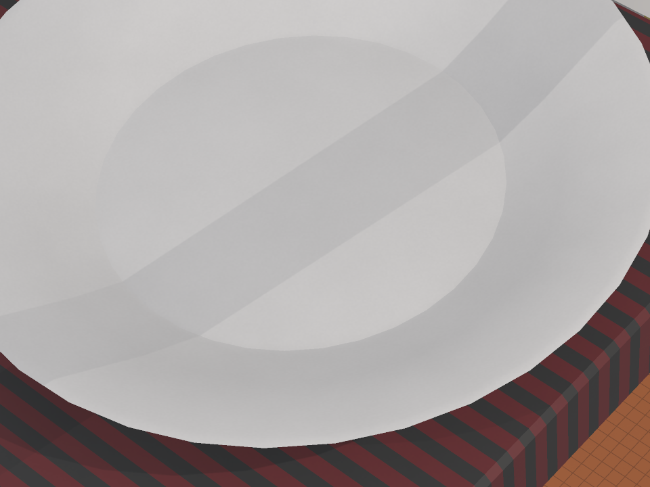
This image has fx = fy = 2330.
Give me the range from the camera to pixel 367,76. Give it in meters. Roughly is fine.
0.66

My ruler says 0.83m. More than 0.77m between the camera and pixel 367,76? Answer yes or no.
Yes

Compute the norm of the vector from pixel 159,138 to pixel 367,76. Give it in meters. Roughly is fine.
0.08

